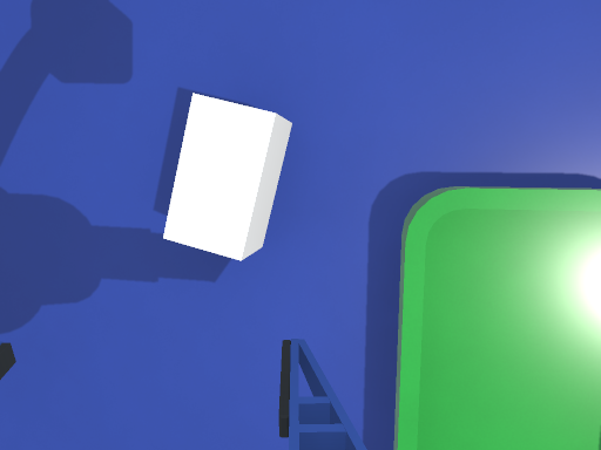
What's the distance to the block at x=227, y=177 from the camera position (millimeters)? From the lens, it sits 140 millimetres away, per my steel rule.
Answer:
140
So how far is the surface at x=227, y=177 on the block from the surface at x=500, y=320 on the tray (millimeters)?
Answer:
105
